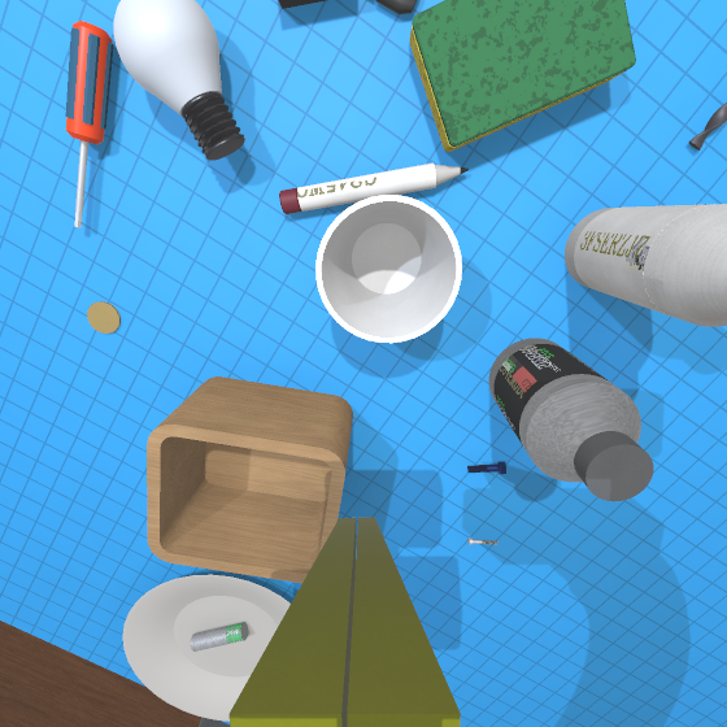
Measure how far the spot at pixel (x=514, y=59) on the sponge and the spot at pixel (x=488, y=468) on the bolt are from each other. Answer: 26.2 cm
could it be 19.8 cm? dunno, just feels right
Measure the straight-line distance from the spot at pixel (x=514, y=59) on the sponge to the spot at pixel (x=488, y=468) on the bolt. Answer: 26.2 cm
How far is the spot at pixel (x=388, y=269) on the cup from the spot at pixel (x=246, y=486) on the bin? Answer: 20.5 cm
